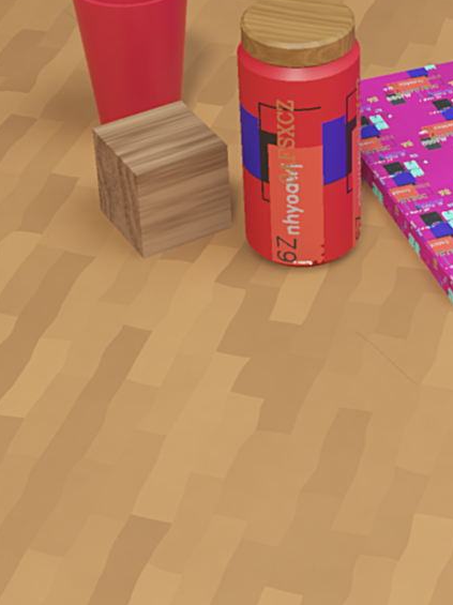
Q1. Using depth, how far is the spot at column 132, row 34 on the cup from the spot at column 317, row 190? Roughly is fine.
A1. about 7 inches

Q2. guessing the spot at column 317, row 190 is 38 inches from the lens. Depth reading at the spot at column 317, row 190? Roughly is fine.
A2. about 39 inches

